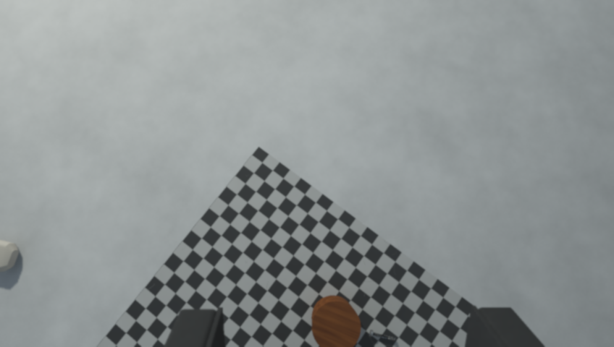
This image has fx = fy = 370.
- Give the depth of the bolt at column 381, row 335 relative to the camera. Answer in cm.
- About 33.7 centimetres.
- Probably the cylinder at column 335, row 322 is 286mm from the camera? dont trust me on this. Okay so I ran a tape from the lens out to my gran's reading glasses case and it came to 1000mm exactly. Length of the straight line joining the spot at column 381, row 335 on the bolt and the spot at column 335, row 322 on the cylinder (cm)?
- It's about 6.1 centimetres.
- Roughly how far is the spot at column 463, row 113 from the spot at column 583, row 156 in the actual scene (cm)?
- That's roughly 12.4 centimetres.
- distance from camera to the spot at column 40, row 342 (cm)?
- I'd say 34.3 centimetres.
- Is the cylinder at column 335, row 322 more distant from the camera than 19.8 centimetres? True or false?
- true
